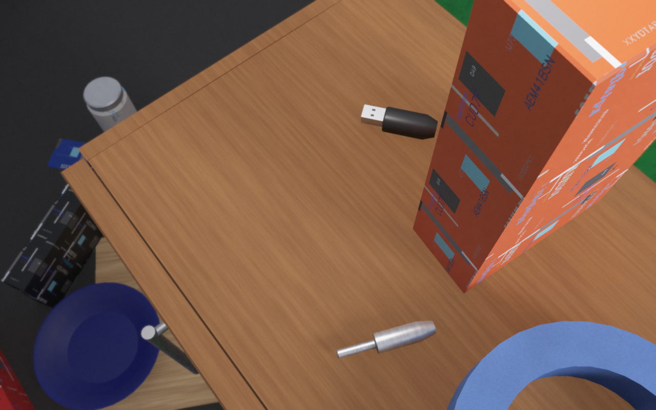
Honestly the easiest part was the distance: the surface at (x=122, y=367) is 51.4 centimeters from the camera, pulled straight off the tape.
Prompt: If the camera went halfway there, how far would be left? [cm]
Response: 25.7 centimetres

